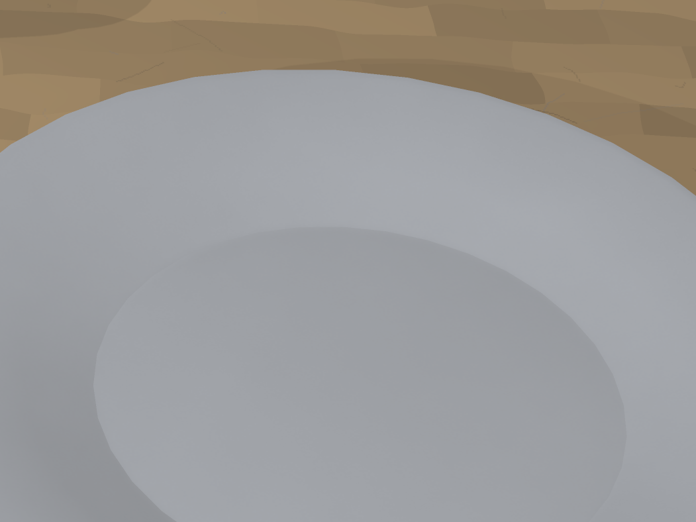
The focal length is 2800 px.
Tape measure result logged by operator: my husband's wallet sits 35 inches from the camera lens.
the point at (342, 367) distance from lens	30.5 inches
